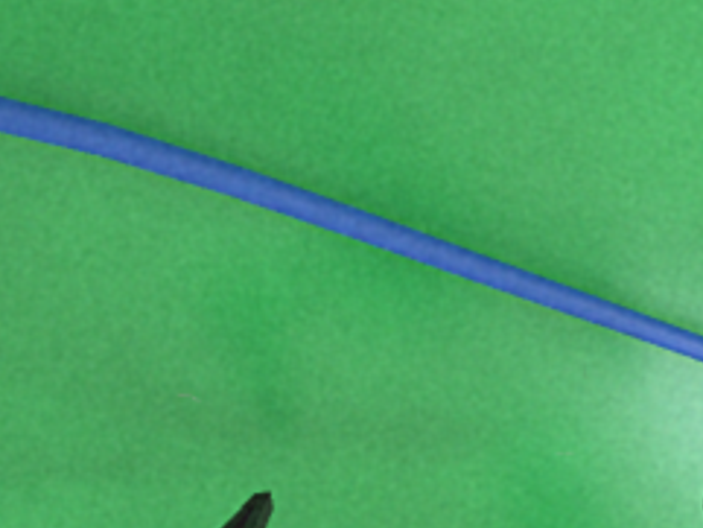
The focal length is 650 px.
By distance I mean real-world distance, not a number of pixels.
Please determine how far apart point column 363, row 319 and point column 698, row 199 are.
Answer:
76 mm
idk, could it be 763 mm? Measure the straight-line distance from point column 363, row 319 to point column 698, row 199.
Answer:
76 mm
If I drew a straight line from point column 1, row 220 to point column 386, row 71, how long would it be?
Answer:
76 mm
